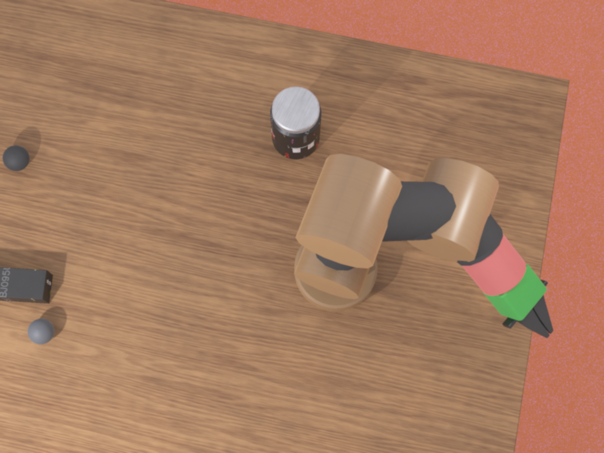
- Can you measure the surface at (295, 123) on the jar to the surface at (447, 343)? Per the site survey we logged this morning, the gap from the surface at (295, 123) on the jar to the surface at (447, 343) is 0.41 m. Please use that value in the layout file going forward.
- 0.41 m
